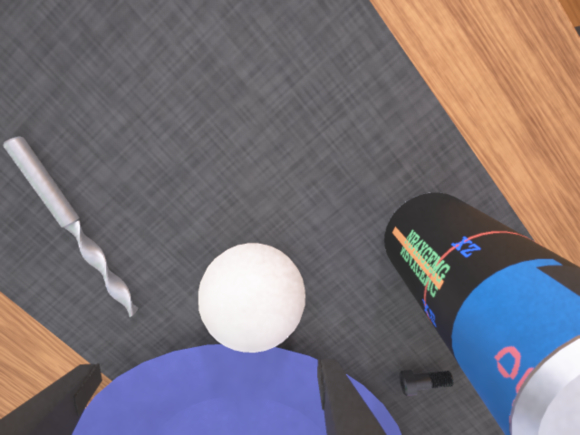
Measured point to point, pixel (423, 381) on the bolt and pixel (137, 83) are 0.246 meters apart.
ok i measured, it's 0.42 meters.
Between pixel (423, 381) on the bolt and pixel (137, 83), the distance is 0.42 meters.
